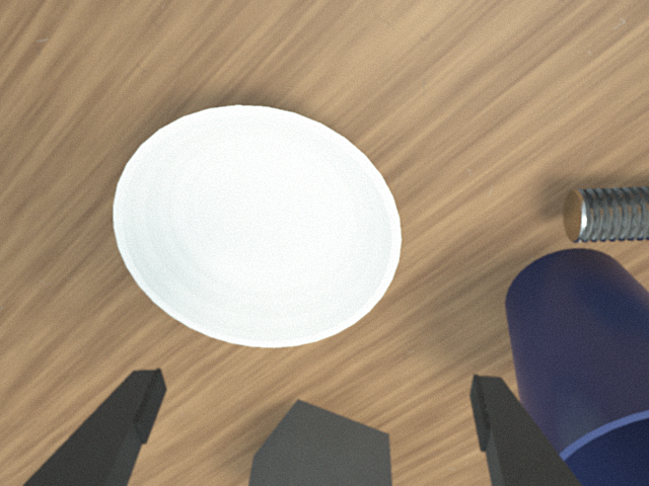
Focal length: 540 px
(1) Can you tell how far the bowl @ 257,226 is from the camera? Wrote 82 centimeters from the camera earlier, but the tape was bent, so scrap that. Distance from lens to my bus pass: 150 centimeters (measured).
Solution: ~21 centimeters
